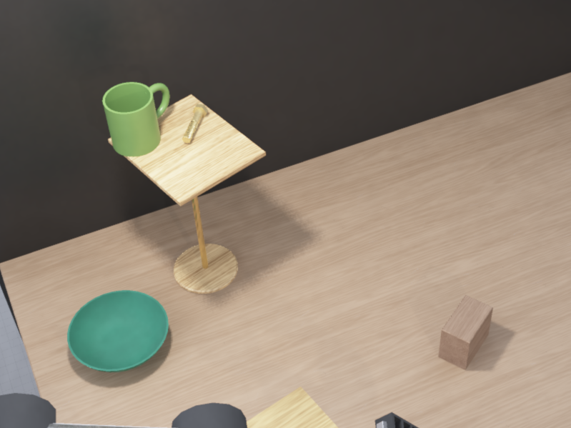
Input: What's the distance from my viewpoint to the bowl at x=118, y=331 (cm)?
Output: 146.2 cm from the camera.
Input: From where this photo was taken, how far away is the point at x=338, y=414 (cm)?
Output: It's roughly 134.6 cm from the lens.
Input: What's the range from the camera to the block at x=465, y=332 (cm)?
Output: About 135.1 cm.
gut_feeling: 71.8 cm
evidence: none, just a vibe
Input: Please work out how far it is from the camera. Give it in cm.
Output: Its depth is about 135.1 cm.
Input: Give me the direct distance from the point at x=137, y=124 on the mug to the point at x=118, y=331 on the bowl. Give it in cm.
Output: 34 cm or so.
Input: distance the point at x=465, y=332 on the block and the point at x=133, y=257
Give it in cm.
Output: They're about 55.3 cm apart.
